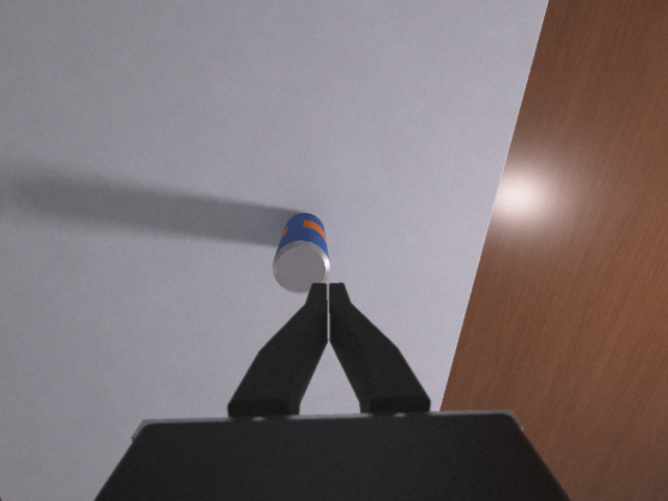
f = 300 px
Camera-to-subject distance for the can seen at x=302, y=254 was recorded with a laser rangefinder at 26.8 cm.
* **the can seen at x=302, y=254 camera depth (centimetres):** 26.8
